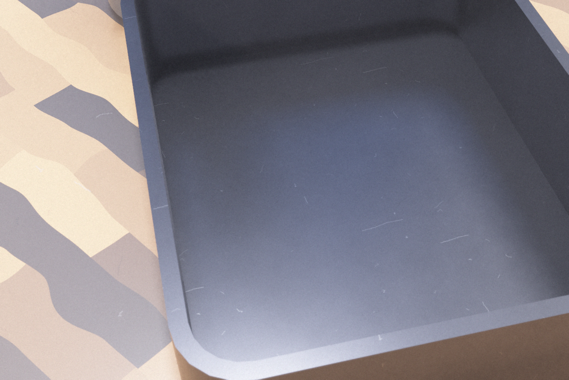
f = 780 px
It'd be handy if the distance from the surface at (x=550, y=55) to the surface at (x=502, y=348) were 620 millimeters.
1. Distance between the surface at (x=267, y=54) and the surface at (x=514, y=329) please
Approximately 283 millimeters.
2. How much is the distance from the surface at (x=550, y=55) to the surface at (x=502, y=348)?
Straight line: 177 millimeters.
